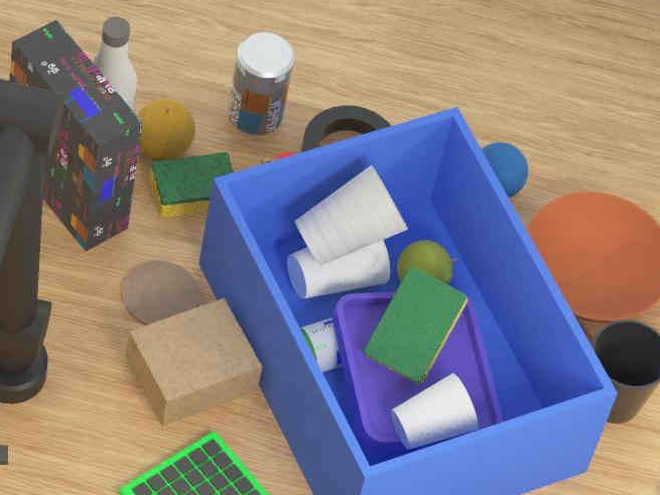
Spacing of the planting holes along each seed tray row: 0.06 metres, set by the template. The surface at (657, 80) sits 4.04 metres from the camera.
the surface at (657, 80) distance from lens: 4.04 metres
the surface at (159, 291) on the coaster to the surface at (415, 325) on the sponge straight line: 0.26 metres
